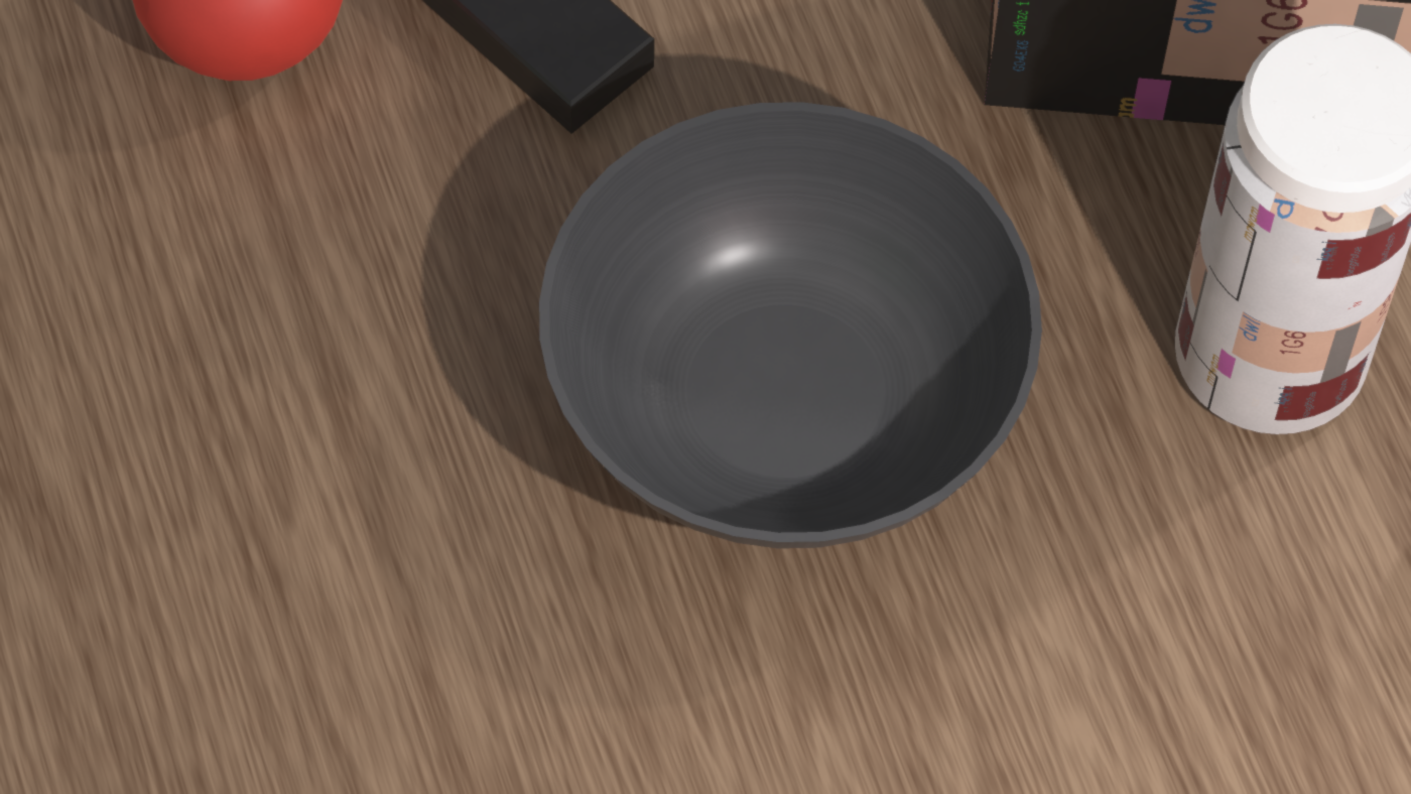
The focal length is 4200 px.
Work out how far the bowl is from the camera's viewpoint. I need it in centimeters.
Looks like 129.9 cm.

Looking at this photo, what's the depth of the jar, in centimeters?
Around 117.6 cm.

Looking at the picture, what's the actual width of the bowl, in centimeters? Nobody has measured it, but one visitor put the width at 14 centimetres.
It measures about 14.8 cm.

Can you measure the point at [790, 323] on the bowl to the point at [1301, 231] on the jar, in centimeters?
It comes to 18.8 cm.

